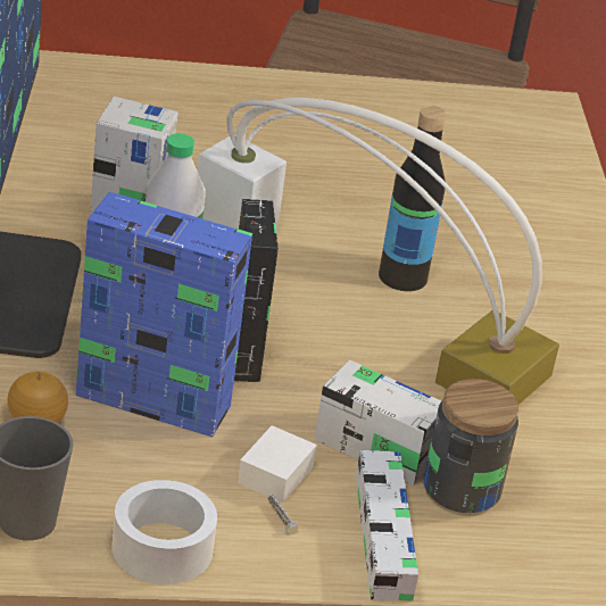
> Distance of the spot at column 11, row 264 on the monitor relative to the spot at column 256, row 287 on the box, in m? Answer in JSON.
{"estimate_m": 0.34}
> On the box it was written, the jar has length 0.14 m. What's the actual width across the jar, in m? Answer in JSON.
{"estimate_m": 0.08}
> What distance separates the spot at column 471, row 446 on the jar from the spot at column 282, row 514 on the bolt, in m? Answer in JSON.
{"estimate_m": 0.21}
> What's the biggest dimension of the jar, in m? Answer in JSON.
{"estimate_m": 0.14}
